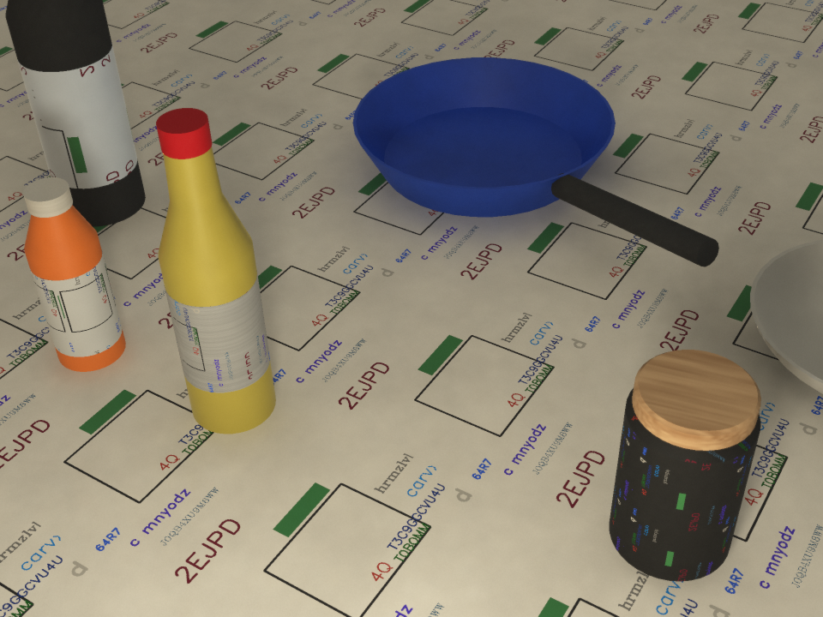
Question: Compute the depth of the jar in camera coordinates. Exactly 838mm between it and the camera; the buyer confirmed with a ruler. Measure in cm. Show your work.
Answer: Distance from the camera = 83.8 cm (given)
Answer: 83.8 cm
